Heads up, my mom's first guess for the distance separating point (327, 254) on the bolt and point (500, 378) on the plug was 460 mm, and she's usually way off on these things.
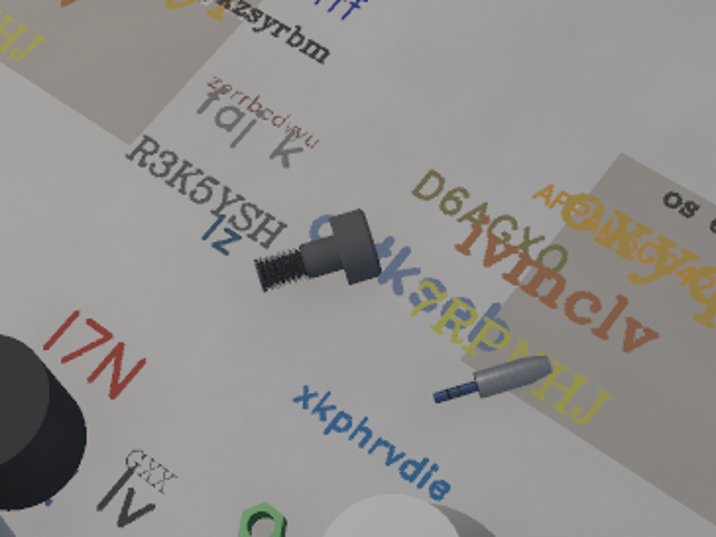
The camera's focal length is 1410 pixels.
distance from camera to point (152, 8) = 524 mm.
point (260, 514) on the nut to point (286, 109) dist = 148 mm.
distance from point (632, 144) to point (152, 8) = 184 mm.
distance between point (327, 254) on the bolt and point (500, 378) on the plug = 68 mm.
